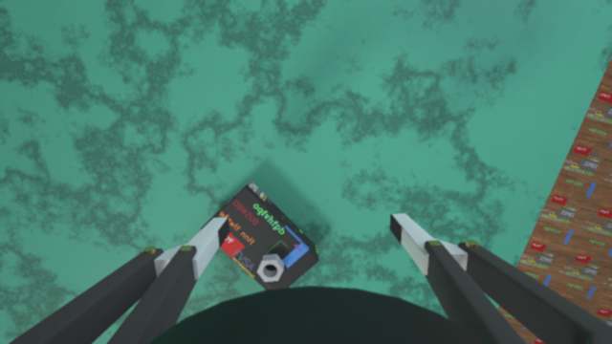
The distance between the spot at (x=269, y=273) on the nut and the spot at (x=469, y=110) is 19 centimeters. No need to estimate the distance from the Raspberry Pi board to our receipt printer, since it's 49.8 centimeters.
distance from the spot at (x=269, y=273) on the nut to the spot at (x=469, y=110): 19 centimeters.
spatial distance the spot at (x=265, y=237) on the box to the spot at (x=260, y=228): 0.7 centimeters.
